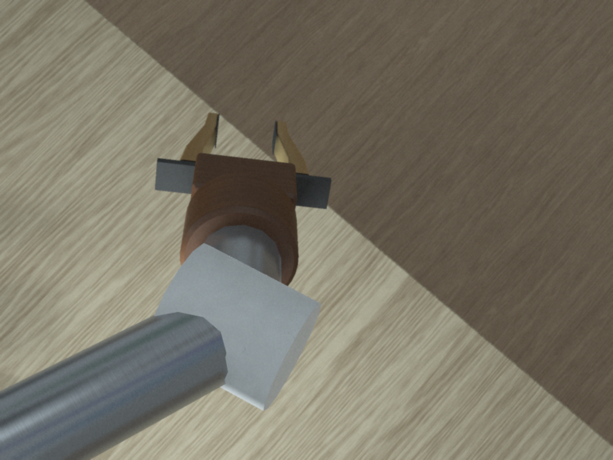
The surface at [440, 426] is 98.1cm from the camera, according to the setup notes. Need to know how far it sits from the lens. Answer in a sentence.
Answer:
It's 98.1cm, as stated.
